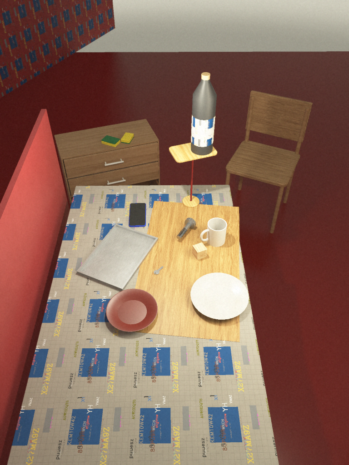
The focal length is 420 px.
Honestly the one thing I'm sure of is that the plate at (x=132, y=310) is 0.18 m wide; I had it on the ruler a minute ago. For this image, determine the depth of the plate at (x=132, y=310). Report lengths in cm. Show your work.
Physical size = 18.0 cm (as stated)
Edges: (106, 310), (157, 310)
Apparent size = 157 - 106 = 51 px
Distance from the camera = focal length · physical size / apparent size = 420 · 18.0 / 51 = 148.2 cm
